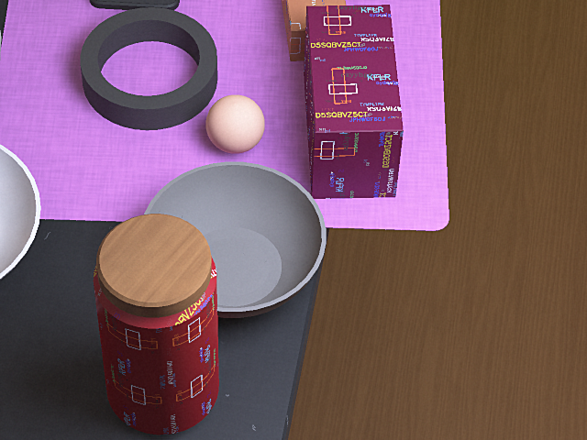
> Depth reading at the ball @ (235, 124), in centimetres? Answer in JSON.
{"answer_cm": 123.3}
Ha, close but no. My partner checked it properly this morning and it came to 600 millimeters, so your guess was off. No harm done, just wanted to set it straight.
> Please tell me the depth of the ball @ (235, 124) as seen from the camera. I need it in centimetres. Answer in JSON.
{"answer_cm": 60}
